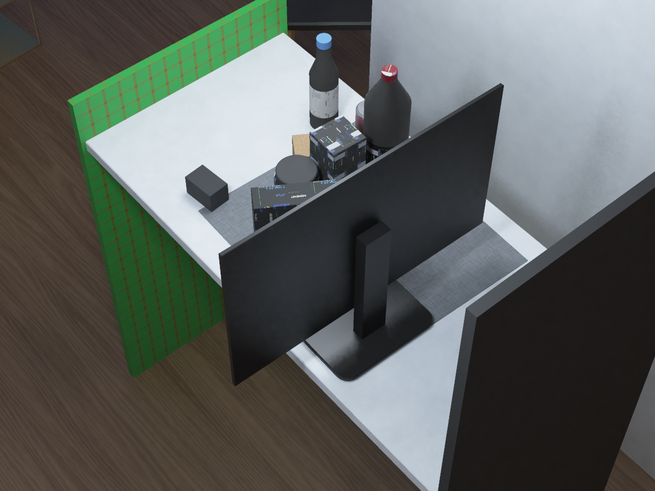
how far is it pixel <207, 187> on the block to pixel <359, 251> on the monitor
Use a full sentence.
The 3D distance between pixel <207, 187> on the block and pixel <359, 251> on the monitor comes to 0.5 meters.
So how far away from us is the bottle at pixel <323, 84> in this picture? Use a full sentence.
The distance between the lens and the bottle at pixel <323, 84> is 2.4 meters.
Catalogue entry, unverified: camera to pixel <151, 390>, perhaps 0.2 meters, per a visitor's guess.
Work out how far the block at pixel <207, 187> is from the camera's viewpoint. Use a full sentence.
The block at pixel <207, 187> is at a depth of 2.4 meters.
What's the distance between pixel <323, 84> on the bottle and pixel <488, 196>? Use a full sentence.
Measured point to point, pixel <323, 84> on the bottle and pixel <488, 196> are 0.7 meters apart.
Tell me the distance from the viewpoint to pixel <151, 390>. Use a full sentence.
The depth of pixel <151, 390> is 3.2 meters.
